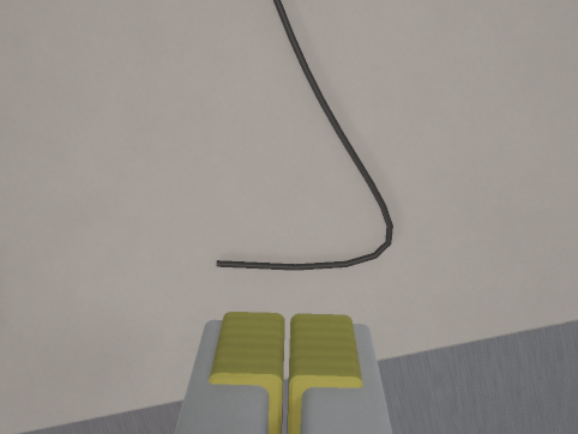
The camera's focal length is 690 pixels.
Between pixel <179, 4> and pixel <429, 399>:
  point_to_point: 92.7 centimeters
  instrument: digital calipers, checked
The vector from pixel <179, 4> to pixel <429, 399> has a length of 92.7 centimeters.
